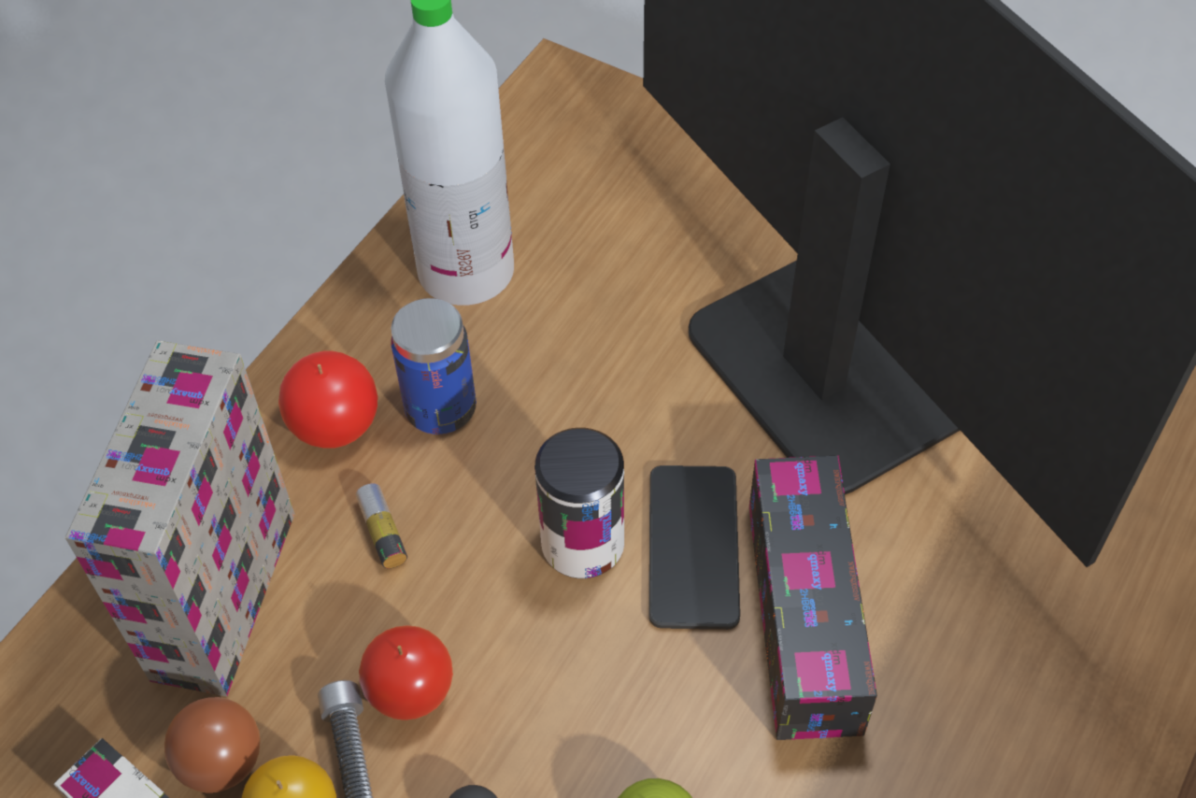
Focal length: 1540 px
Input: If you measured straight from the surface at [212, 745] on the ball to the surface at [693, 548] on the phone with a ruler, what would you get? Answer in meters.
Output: 0.393 m.
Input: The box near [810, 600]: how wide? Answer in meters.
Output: 0.074 m.
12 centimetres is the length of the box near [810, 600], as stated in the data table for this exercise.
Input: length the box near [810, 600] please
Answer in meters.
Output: 0.12 m.
